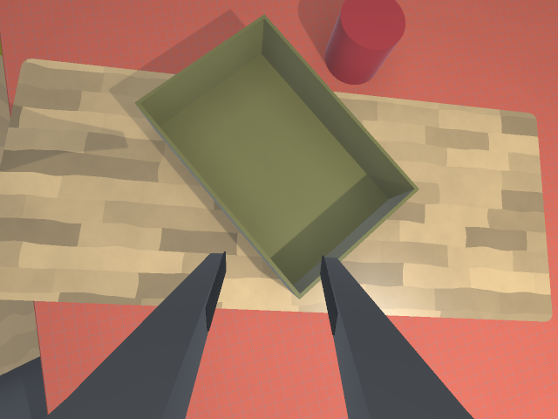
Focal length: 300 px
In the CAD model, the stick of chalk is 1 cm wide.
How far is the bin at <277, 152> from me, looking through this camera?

30 cm

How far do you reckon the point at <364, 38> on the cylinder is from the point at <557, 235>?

28 cm

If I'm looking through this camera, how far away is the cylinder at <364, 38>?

26 cm

